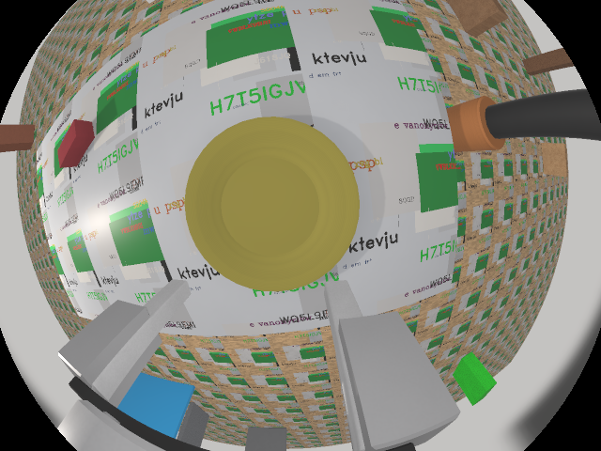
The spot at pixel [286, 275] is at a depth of 226 mm.
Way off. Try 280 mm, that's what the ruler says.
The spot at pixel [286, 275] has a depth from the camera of 280 mm.
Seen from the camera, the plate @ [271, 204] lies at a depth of 265 mm.
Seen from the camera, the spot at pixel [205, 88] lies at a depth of 224 mm.
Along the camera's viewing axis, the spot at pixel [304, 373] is 1461 mm out.
